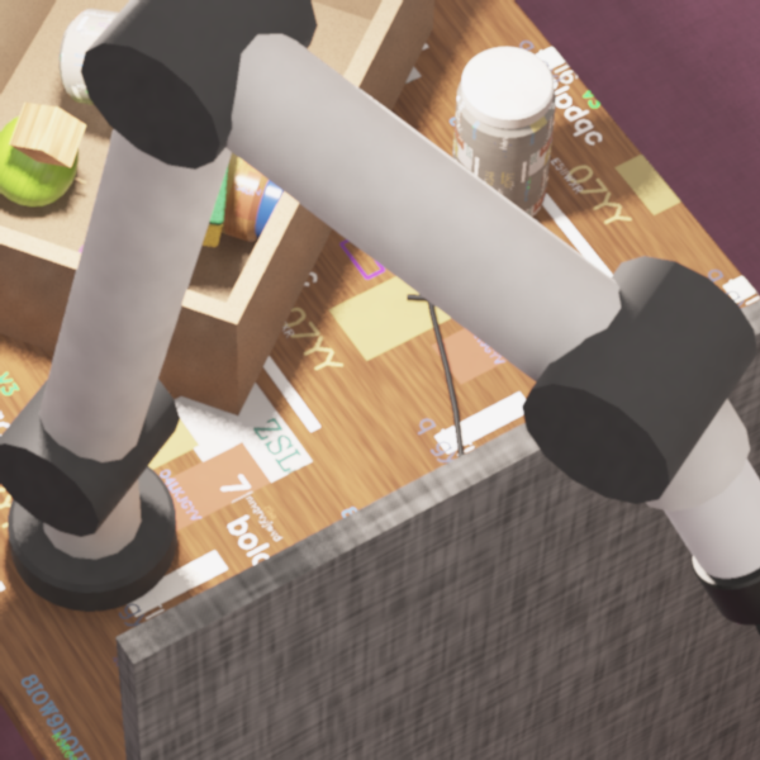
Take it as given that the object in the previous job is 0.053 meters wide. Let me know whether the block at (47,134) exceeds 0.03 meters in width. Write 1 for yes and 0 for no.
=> 1
